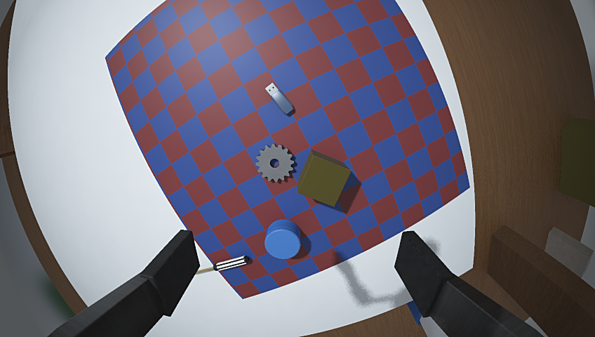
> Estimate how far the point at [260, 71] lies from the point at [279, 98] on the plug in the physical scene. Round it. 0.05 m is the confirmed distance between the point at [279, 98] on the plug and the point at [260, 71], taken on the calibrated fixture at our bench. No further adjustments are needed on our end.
0.05 m
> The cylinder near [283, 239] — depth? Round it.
0.31 m
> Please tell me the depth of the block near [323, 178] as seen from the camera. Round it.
0.27 m
